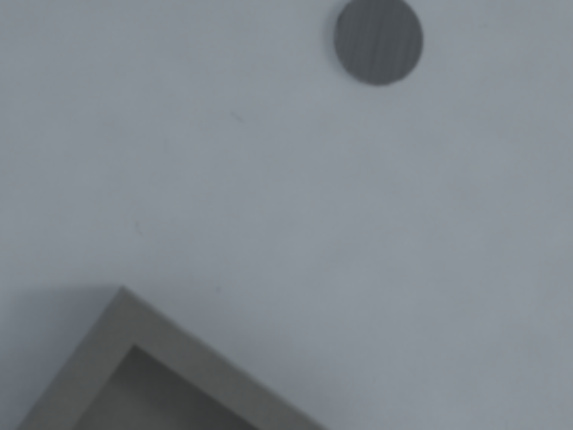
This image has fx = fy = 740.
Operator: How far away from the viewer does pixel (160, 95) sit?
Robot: 17.1 centimetres
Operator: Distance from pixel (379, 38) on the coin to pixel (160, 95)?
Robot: 5.5 centimetres
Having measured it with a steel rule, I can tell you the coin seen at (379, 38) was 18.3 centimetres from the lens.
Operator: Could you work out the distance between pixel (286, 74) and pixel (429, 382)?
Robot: 8.5 centimetres
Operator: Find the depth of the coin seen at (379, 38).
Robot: 18.3 centimetres
